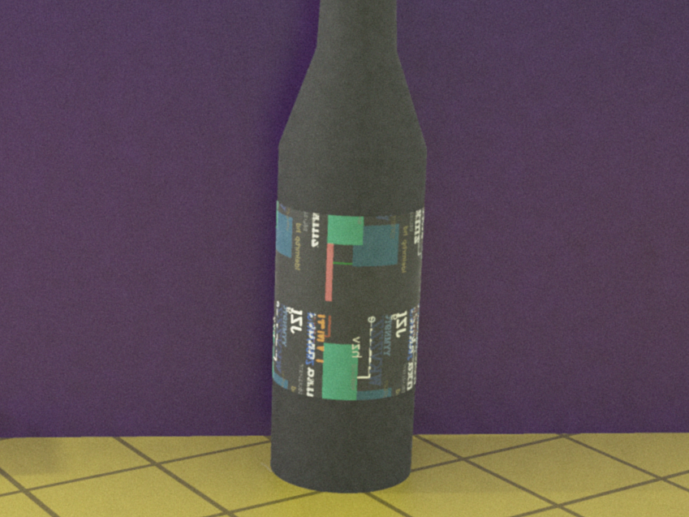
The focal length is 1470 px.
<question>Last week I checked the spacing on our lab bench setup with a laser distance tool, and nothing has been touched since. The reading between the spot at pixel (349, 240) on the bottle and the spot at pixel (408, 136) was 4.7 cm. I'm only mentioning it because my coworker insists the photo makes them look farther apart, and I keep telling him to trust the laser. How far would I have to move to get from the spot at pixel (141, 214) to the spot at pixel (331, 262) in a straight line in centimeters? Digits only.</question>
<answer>9.9</answer>
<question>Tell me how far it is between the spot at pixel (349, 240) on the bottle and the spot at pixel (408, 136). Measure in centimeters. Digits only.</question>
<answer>4.7</answer>
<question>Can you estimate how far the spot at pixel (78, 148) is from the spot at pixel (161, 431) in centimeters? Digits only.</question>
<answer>13.1</answer>
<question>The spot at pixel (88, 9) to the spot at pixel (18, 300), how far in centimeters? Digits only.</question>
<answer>12.8</answer>
